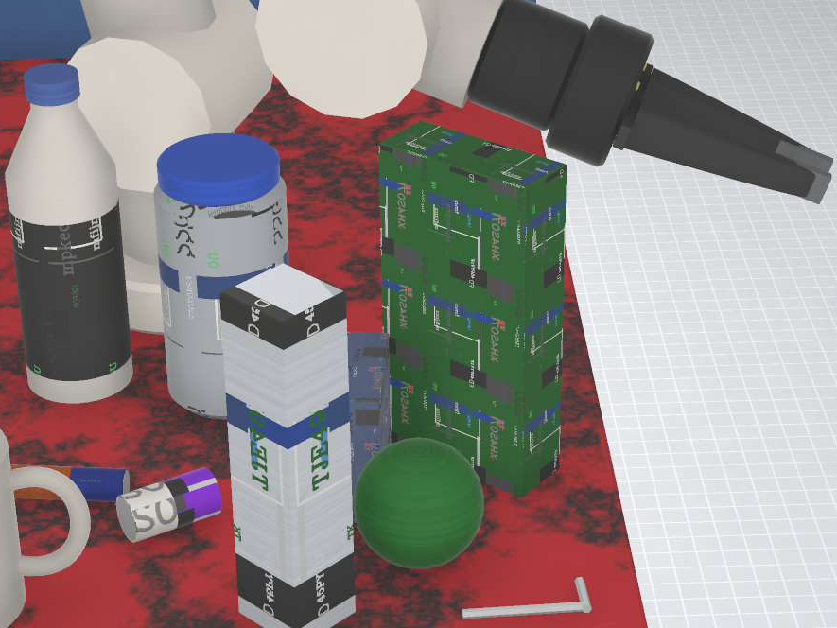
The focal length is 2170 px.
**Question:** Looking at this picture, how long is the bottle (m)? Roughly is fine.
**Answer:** Around 0.2 m

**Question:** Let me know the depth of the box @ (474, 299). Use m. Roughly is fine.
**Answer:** Around 1.13 m

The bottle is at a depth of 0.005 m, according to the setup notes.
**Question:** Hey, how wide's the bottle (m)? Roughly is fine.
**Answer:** Around 0.06 m

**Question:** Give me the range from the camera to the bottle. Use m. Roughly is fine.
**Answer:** 0.005 m can't be right. It looks like about 1.22 m.

